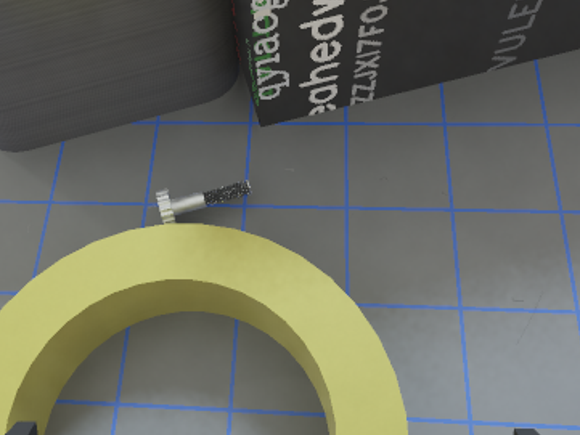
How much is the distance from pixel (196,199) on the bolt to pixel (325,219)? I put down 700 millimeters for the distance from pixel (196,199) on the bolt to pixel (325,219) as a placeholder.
About 39 millimeters.

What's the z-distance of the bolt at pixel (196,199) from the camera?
Around 190 millimeters.

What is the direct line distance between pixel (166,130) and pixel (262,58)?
approx 46 millimeters

